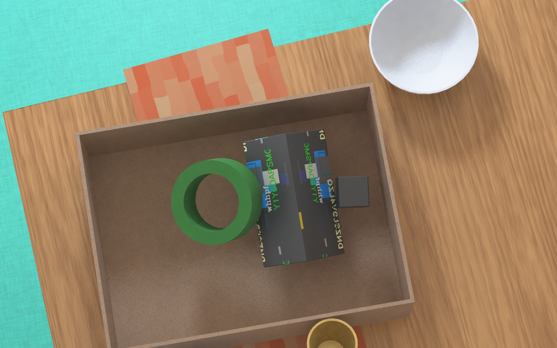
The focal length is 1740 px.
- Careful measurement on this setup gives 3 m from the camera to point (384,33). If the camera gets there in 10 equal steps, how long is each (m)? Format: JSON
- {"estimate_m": 0.3}
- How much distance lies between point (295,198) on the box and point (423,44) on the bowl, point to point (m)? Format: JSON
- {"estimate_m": 0.4}
